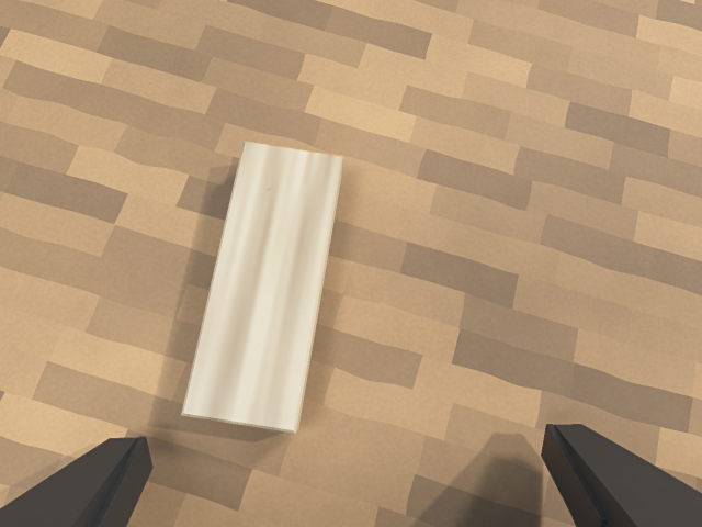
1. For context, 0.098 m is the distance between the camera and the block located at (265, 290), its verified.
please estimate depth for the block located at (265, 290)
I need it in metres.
0.098 m.
